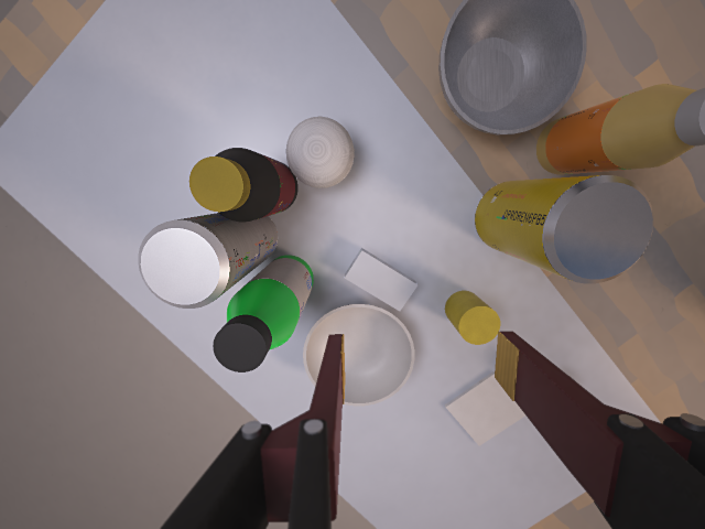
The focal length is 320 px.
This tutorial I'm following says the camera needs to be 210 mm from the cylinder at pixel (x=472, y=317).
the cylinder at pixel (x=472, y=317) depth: 286 mm
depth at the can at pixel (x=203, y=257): 184 mm
